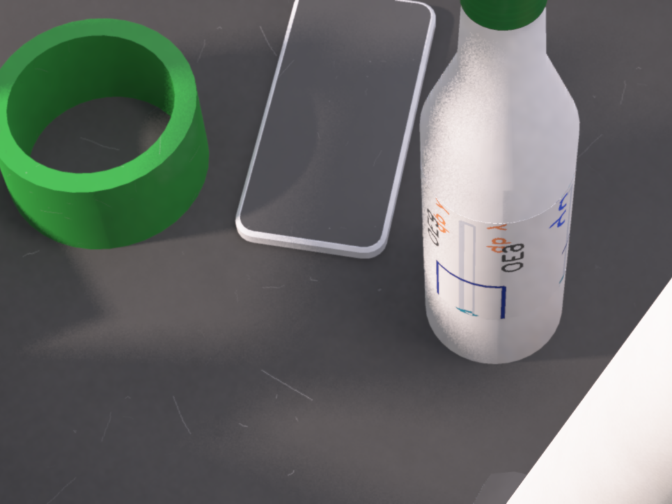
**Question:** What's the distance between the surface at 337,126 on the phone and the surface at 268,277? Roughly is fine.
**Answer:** 3 inches

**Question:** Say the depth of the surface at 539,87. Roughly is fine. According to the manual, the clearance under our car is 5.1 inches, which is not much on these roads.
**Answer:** 26 inches

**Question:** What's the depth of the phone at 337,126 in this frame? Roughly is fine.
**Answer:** 34 inches

